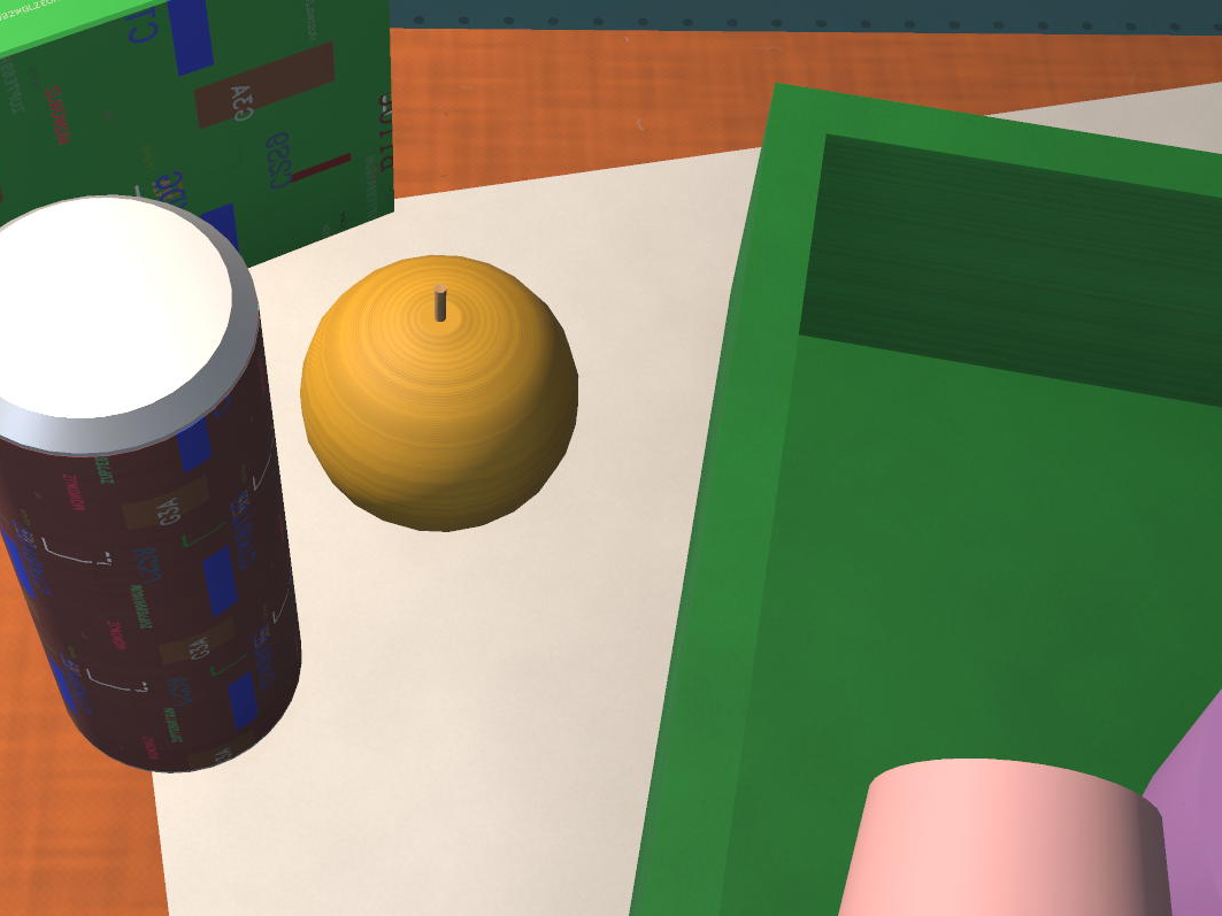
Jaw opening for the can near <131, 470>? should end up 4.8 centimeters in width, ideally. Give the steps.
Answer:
Distance ≈ 34.0 cm
Endpoints: (1, 533), (274, 432)
Span in pixels = √((274 − 1)² + (533 − 432)²) = 291 px
Focal length ≈ 1940 px
Physical span = distance × span in pixels / focal length = 34.0 × 291 / 1940 = 5.1 cm
